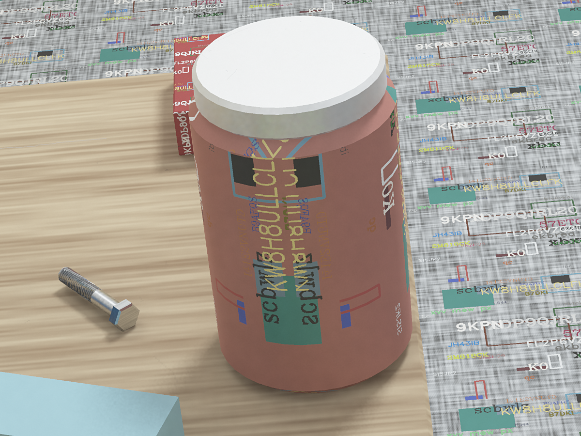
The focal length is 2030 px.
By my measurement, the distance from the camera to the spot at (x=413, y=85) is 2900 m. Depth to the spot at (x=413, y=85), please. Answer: That 2900 m doesn't fit this picture. I'd estimate 2877 mm.
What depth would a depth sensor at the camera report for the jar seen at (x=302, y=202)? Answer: About 814 mm.
